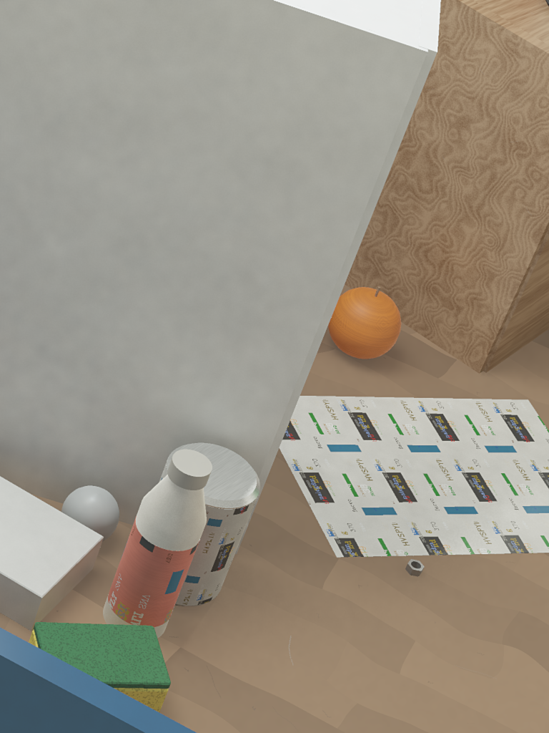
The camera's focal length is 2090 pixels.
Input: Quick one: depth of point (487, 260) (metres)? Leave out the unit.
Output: 2
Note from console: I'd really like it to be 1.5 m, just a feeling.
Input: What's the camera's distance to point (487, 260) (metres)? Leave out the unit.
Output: 2
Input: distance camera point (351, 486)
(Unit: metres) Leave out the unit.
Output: 1.8
